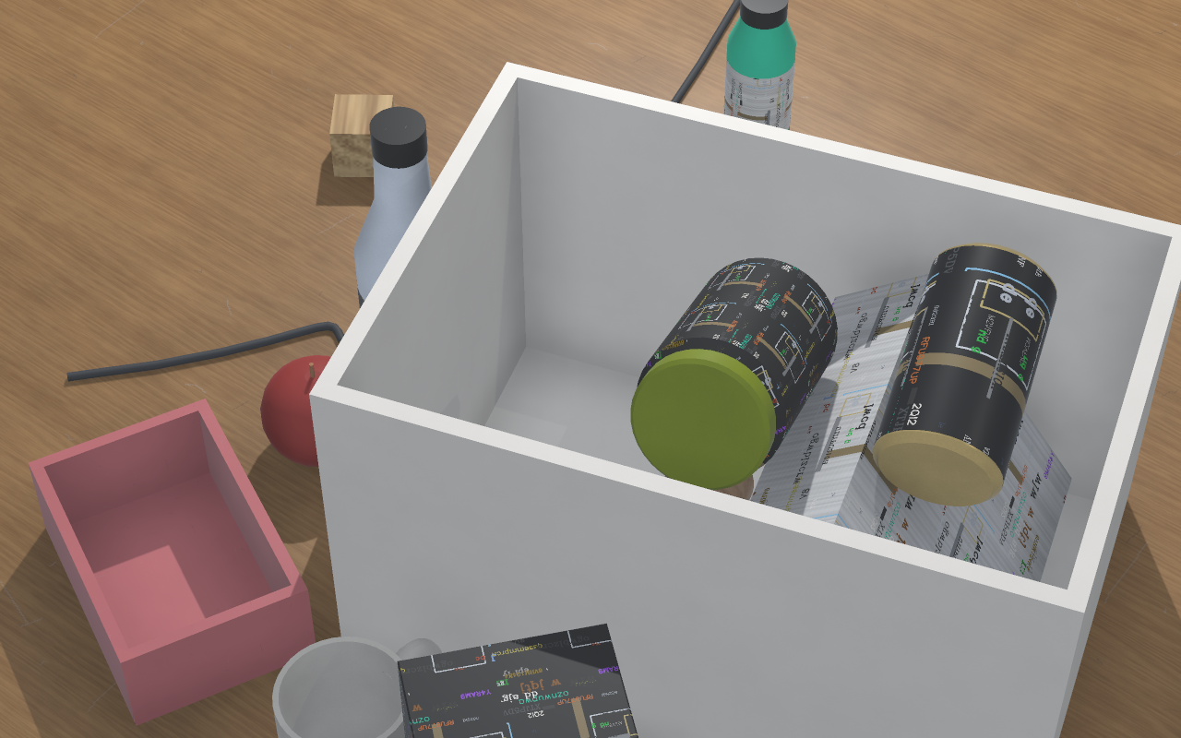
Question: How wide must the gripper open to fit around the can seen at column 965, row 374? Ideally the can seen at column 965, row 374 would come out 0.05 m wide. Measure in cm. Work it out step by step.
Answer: Distance from the camera ~ 122.2 cm
Edges: (902, 355), (1029, 392)
Span in pixels = sqrt((1029 - 902)**2 + (392 - 355)**2) = 132 px
Focal length ~ 2460 px
Actual span = distance from the camera * span in pixels / focal length = 122.2 * 132 / 2460 = 6.6 cm
